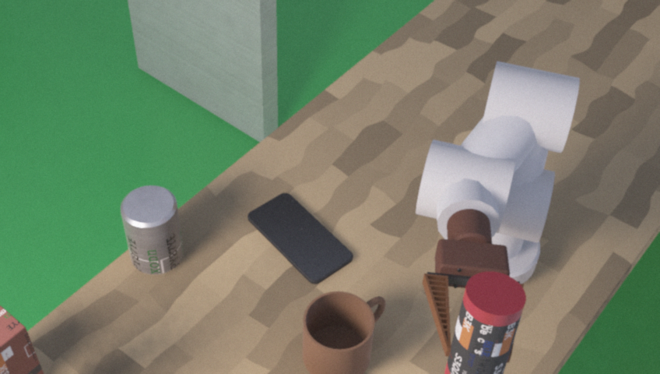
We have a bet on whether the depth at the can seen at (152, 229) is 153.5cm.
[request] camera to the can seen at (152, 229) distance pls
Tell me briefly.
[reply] 117.5cm, roughly.
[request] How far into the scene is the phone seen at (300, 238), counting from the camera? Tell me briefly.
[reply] Somewhere near 129.3cm.
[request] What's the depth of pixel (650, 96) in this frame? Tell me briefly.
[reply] Roughly 153.6cm from the viewpoint.
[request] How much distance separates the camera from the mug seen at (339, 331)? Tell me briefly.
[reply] I'd say 119.4cm.
